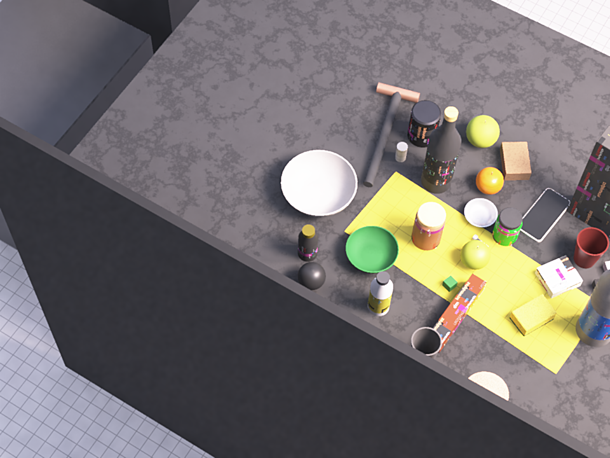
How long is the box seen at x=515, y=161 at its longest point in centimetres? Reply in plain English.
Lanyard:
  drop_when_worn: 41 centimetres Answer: The overall length of the box seen at x=515, y=161 works out to 10 centimetres.
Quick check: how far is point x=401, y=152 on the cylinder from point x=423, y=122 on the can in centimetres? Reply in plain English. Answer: Measured point to point, point x=401, y=152 on the cylinder and point x=423, y=122 on the can are 9 centimetres apart.
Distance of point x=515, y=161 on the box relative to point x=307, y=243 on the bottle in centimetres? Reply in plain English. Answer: In the real scene, point x=307, y=243 on the bottle and point x=515, y=161 on the box are separated by 59 centimetres, point to point.
